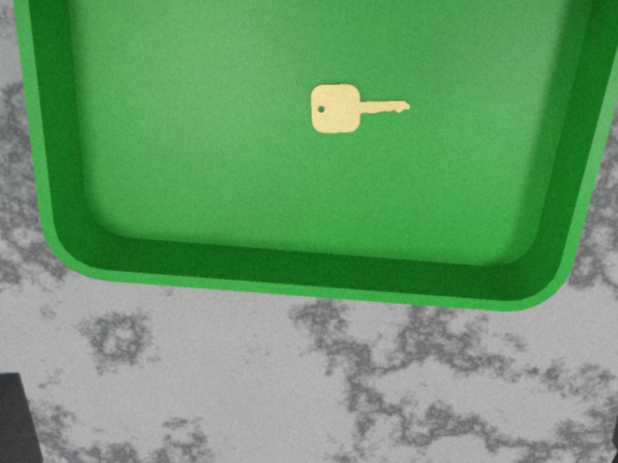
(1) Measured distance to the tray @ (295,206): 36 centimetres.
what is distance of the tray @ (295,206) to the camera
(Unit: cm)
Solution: Relative to the camera, the tray @ (295,206) sits at a depth of 36 cm.
